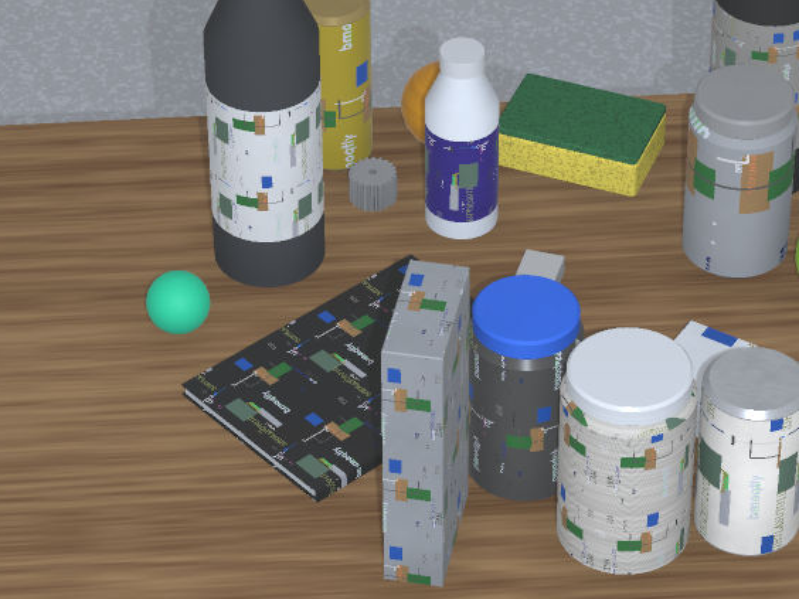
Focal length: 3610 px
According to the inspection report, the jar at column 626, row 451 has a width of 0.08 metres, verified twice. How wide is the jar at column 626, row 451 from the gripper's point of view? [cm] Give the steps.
True size ≈ 8.0 cm (given)
No estimate is needed, so the answer is 8.0 cm.
